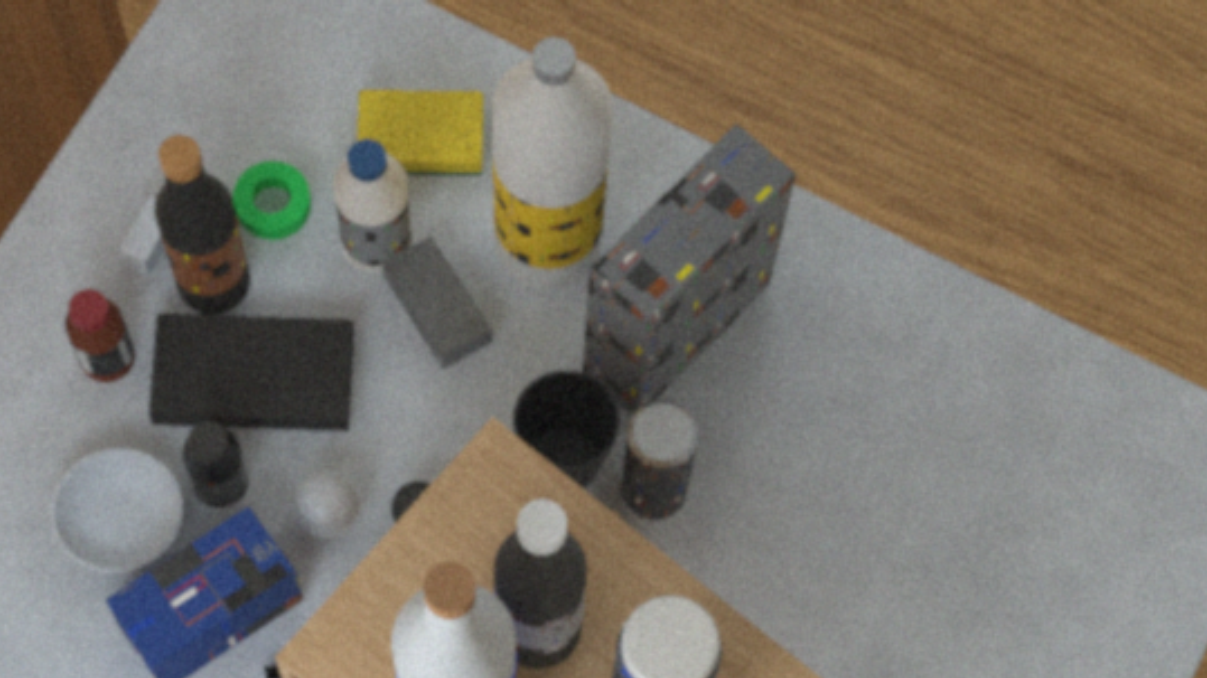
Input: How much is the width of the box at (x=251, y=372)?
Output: 0.09 m or so.
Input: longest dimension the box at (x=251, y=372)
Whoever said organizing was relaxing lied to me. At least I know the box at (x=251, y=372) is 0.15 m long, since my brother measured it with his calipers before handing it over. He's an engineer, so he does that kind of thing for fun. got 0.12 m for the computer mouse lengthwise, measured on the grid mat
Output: The stated value is 0.15 m.
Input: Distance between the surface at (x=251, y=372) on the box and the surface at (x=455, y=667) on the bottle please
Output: I get 0.55 m.
